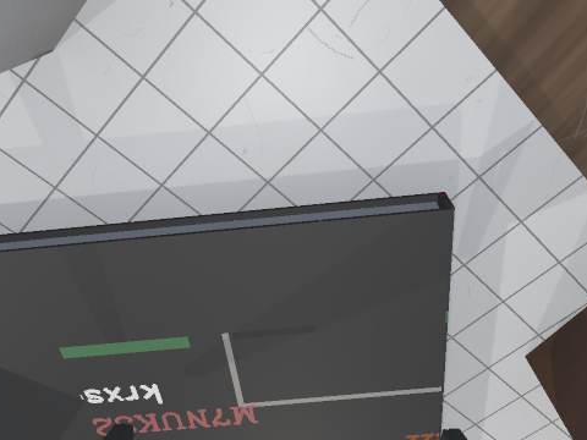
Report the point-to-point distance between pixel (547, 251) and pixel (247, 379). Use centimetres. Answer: 8.9 cm
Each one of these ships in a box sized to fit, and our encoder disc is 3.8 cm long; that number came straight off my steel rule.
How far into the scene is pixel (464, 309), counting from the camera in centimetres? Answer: 13.8 cm
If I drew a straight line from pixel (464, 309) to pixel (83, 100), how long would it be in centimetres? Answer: 11.3 cm
